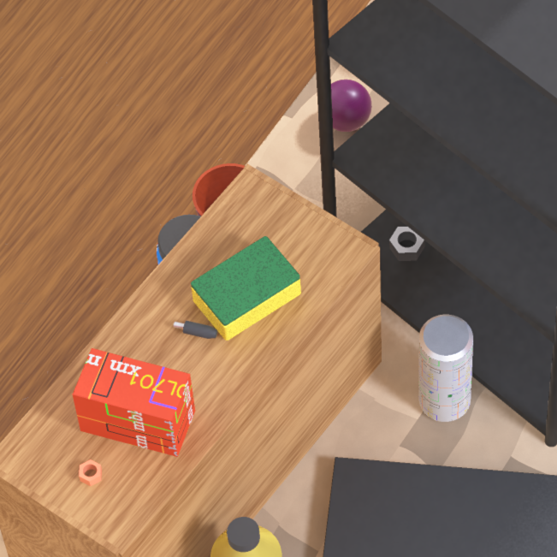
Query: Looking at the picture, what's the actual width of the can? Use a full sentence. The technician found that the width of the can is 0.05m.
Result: The can measures 0.05m across.
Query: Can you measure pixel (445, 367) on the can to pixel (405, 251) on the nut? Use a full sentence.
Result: In the real scene, pixel (445, 367) on the can and pixel (405, 251) on the nut are separated by 0.21m, point to point.
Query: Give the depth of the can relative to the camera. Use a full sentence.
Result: Seen from the camera, the can lies at a depth of 2.56m.
